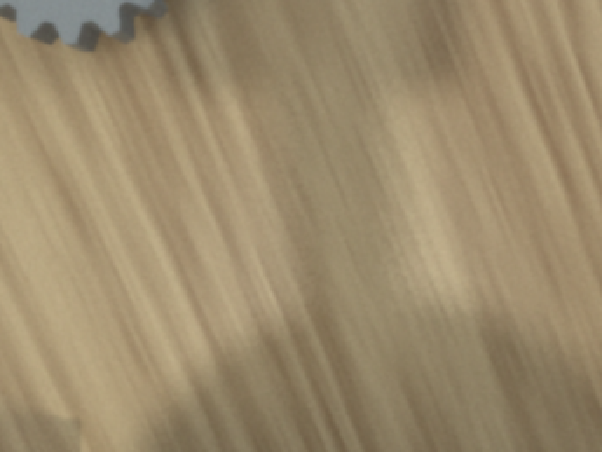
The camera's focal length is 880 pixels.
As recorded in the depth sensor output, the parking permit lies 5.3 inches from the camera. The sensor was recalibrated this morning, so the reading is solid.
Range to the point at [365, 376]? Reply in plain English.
Somewhere near 4.4 inches.
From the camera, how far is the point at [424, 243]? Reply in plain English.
Somewhere near 4.3 inches.
